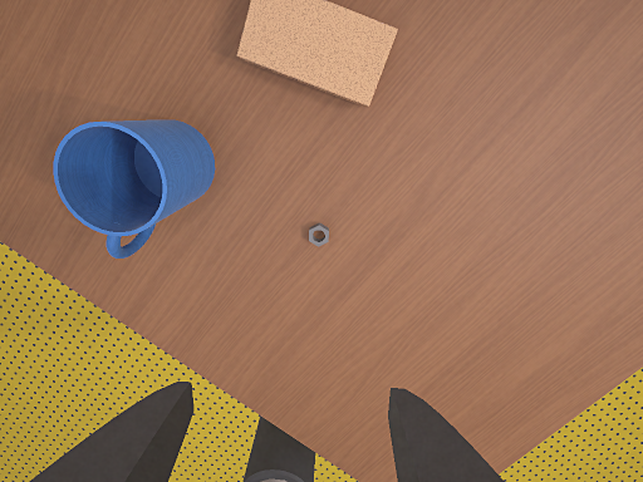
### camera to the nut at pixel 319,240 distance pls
38.1 cm

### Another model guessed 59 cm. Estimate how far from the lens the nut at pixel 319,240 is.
38.1 cm

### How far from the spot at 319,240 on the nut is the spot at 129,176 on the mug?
18.7 cm

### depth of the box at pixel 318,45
29.7 cm

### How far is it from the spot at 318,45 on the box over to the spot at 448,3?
11.9 cm

